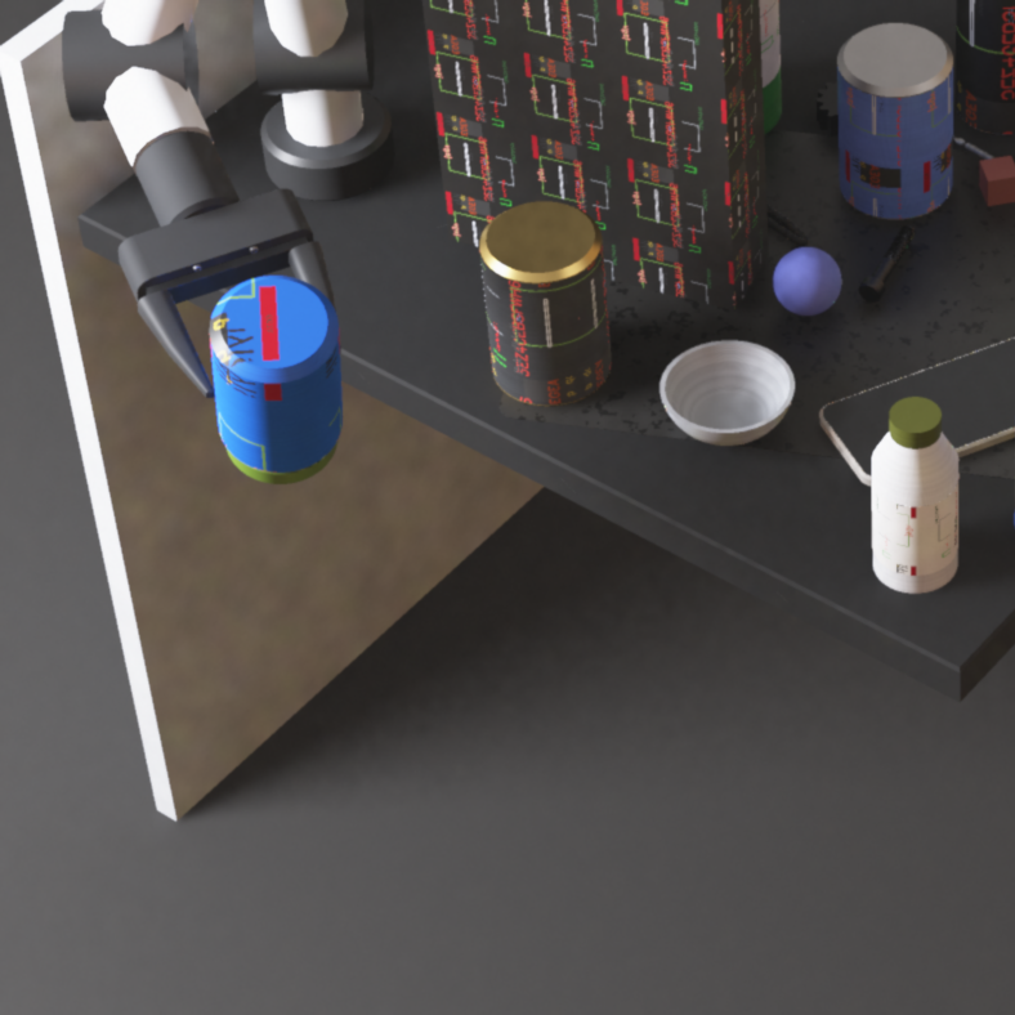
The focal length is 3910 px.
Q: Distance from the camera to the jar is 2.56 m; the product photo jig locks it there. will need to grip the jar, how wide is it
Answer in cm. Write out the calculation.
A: Depth ≈ 256.0 cm (your figure)
Edges: (214, 382), (340, 377)
Size in the image = sqrt((340 - 214)^2 + (382 - 377)^2) = 126 px
Actual size = depth * size in the image / focal length = 256.0 * 126 / 3910 = 8.2 cm
